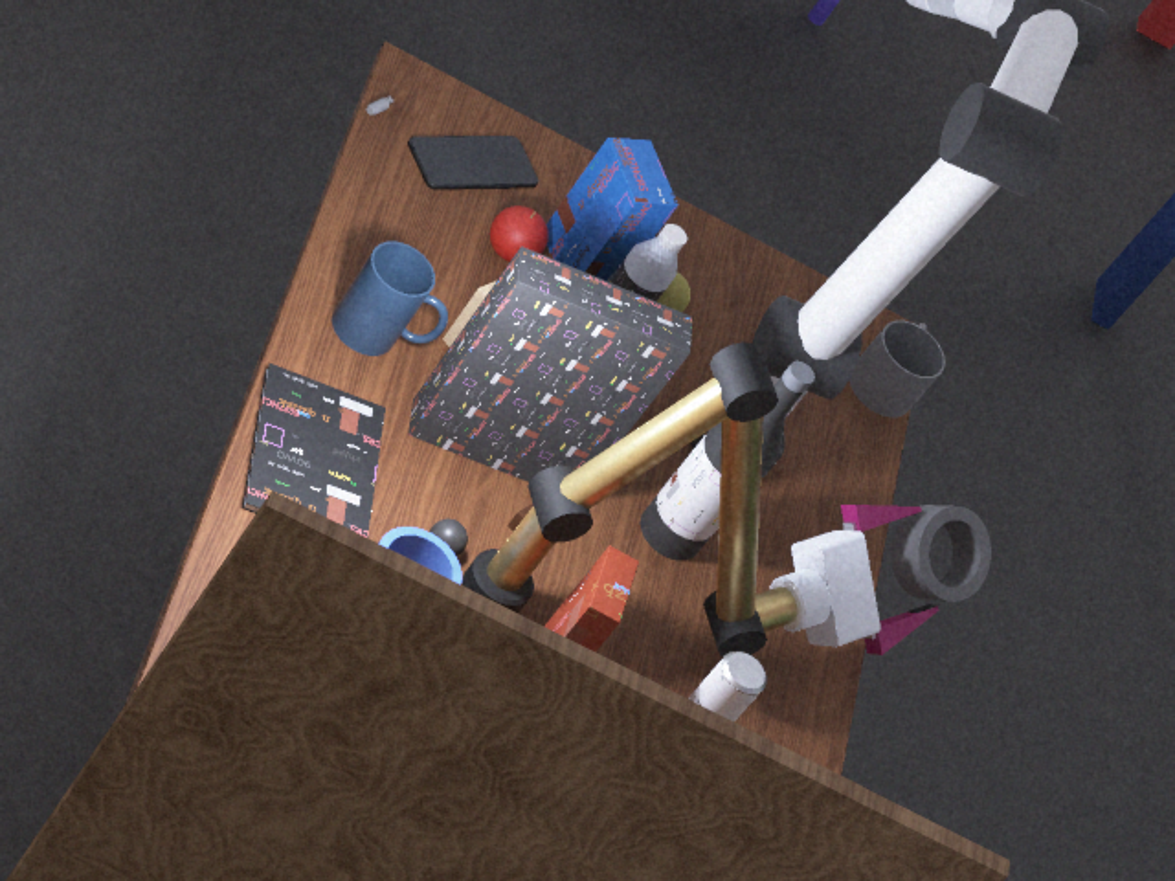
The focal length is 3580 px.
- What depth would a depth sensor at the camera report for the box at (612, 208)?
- 4.09 metres
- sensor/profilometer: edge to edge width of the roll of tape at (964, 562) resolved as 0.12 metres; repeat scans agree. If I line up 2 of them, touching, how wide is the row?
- 0.24 metres
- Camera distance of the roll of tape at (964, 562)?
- 4.16 metres
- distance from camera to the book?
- 3.93 metres
